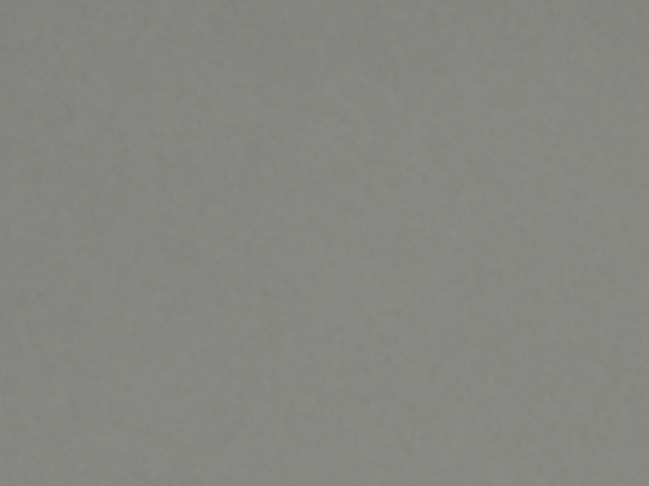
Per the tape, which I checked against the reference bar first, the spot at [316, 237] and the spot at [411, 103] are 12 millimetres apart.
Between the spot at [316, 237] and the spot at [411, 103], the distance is 12 millimetres.
